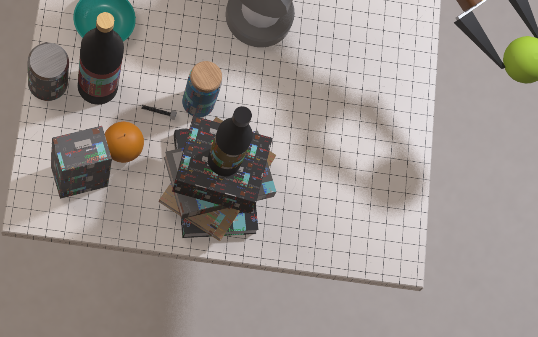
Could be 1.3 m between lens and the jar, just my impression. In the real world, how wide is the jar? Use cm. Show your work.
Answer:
Distance ~ 258.8 cm
Endpoints: (186, 84), (218, 93)
Apparent size = sqrt((218 - 186)**2 + (93 - 84)**2) = 33 px
Focal length ~ 1430 px
Real size = distance * apparent size / focal length = 258.8 * 33 / 1430 = 6.0 cm
